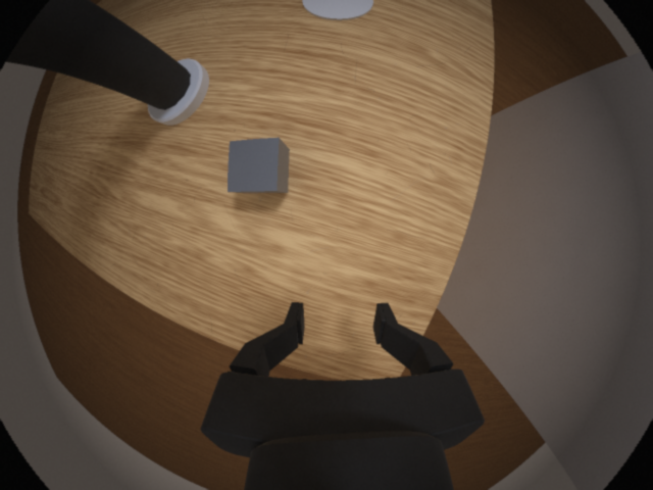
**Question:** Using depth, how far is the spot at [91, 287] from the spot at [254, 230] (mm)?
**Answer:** Just about 1979 mm.

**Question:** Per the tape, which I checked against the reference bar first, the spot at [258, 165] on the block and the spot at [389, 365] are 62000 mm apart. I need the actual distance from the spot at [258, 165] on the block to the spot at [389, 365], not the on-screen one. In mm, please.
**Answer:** Roughly 277 mm. The 62000 mm figure must have the wrong number or unit.

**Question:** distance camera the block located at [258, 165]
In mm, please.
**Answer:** About 180 mm.

